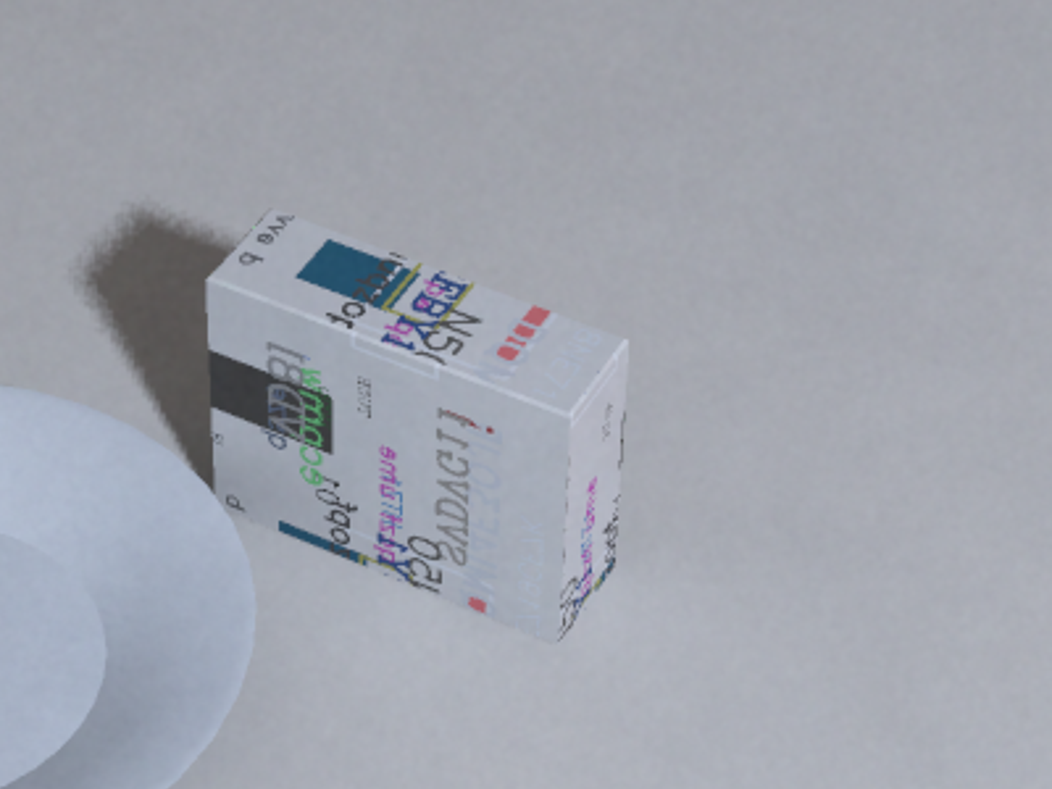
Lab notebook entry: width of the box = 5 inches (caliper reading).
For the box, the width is 5 inches.
